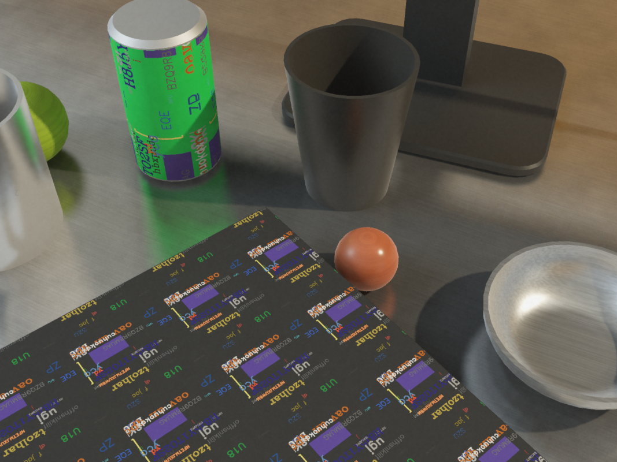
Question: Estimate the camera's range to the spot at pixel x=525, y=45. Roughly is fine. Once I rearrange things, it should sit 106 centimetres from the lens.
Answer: about 71 centimetres

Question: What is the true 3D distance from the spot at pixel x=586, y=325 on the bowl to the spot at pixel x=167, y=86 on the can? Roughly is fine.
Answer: about 31 centimetres

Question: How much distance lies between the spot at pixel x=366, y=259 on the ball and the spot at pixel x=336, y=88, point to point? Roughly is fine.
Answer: about 15 centimetres

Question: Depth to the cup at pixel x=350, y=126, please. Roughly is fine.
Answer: about 49 centimetres

